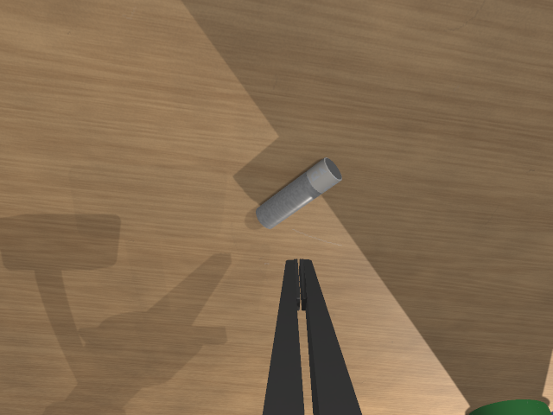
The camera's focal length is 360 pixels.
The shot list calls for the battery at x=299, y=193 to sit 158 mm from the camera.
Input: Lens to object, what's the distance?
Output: 184 mm
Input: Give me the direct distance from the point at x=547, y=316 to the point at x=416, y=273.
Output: 132 mm
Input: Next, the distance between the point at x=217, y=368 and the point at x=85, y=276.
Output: 169 mm
